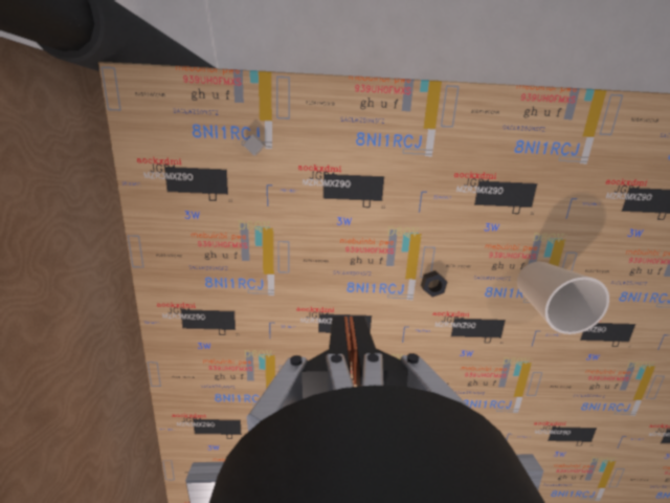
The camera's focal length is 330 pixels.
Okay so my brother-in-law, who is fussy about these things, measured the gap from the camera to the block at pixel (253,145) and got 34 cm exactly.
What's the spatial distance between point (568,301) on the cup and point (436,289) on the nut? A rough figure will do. 15 cm
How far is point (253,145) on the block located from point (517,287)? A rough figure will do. 36 cm
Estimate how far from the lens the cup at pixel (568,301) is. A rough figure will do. 38 cm
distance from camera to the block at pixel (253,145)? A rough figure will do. 34 cm
